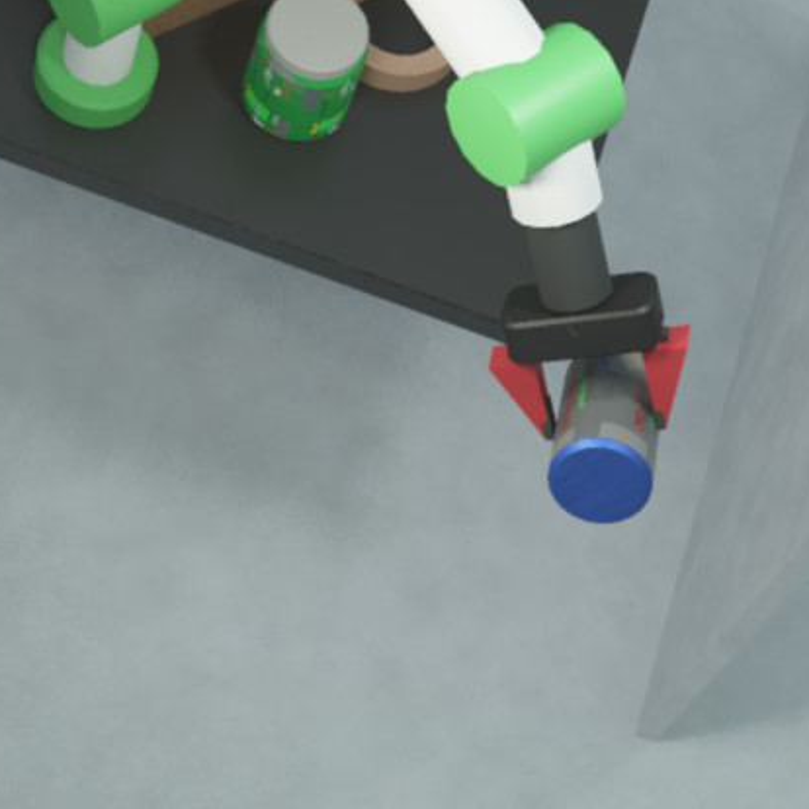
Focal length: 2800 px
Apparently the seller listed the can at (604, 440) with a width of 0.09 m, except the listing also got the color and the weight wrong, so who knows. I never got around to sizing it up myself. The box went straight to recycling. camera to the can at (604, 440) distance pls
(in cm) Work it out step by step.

Real size ≈ 6.5 cm
Opposite edges: (555, 430), (657, 442)
Size in pixels = sqrt((657 - 555)^2 + (442 - 430)^2) = 103 px
Distance from the camera = focal length * real size / size in pixels = 2800 * 6.5 / 103 = 176.7 cm
